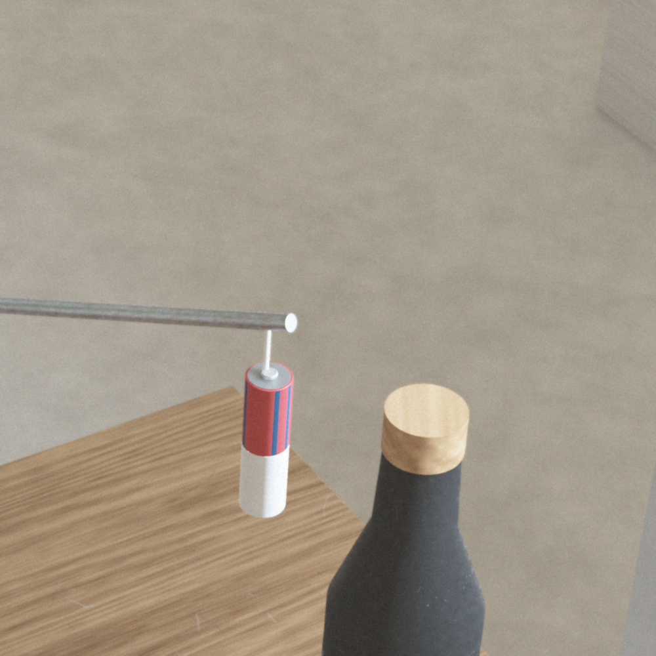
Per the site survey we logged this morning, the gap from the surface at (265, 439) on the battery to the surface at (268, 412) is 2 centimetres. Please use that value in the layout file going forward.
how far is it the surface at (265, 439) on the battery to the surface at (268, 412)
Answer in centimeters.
2
